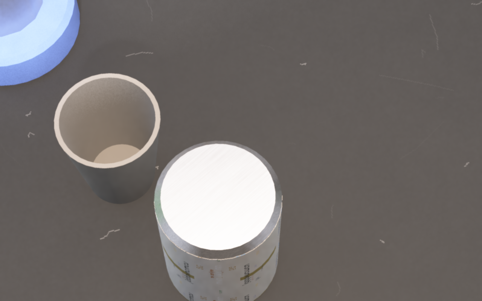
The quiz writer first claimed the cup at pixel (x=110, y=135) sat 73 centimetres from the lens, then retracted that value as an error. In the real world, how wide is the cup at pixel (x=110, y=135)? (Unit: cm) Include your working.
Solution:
Depth ~ 66.3 cm
Edge pixels: (74, 165), (157, 105)
Size in the image = sqrt((157 - 74)**2 + (165 - 105)**2) = 102 px
Focal length ~ 1060 px
True size = depth * size in the image / focal length = 66.3 * 102 / 1060 = 6.4 cm
